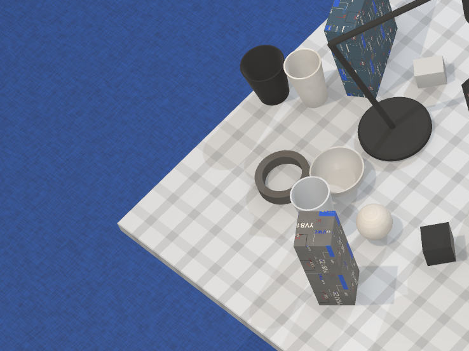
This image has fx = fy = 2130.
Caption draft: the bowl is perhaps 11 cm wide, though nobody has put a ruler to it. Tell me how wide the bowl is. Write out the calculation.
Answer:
Distance from the camera ≈ 394.3 cm
Edges: (321, 152), (357, 186)
Span in the image = sqrt((357 - 321)^2 + (186 - 152)^2) = 50 px
Actual span = distance from the camera * span in the image / focal length = 394.3 * 50 / 2130 = 9.3 cm
